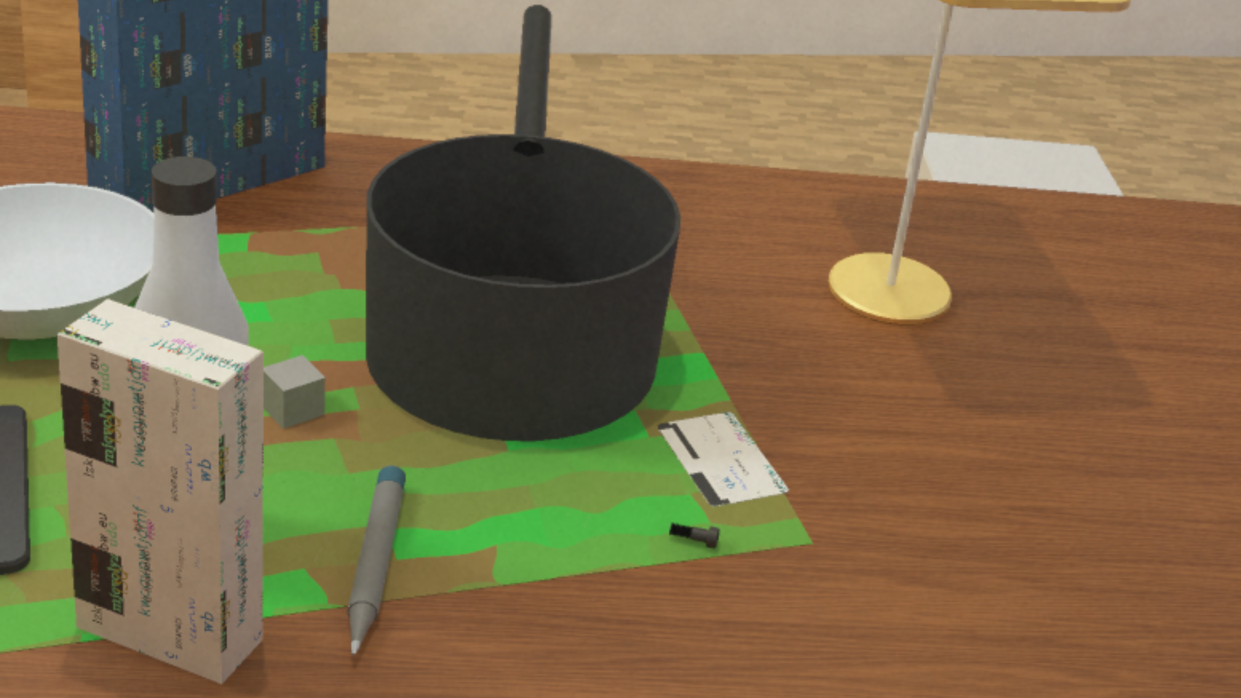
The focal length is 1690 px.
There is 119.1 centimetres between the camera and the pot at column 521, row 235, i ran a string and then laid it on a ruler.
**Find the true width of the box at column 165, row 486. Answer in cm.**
9.4

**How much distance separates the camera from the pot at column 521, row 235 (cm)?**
119.1

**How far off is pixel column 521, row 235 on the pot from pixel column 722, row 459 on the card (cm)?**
24.1

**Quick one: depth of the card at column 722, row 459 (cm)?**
105.5

